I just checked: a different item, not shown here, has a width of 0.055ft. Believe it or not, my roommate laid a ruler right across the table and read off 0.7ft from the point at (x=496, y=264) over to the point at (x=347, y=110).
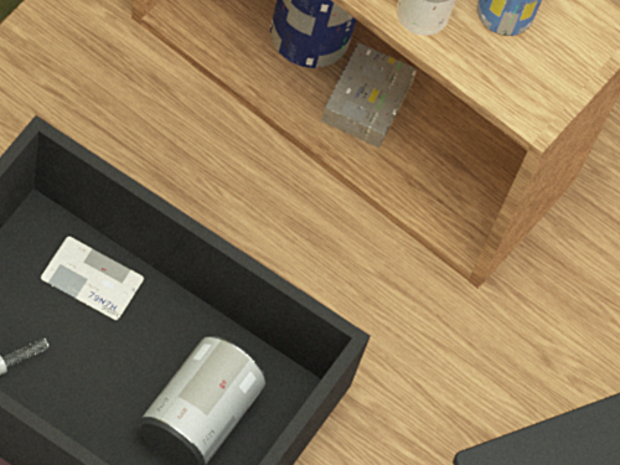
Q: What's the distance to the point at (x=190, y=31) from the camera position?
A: 8.3ft
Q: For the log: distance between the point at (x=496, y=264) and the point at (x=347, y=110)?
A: 0.7ft
